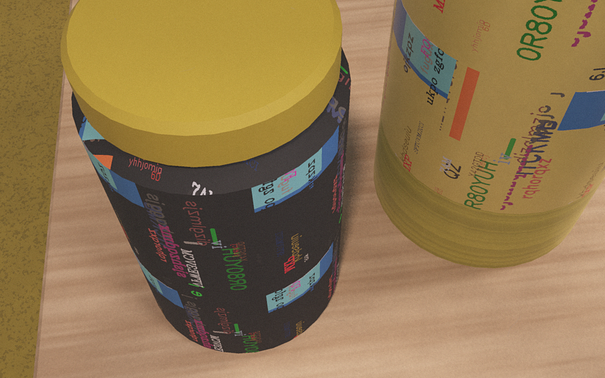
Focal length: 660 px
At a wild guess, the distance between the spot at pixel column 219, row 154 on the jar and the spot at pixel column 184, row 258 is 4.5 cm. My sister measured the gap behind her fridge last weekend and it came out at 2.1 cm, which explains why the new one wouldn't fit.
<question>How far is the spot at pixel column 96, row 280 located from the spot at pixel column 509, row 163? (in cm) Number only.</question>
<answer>16.1</answer>
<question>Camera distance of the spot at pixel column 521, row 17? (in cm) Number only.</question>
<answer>16</answer>
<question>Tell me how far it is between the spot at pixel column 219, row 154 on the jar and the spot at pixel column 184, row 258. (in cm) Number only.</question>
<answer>4.6</answer>
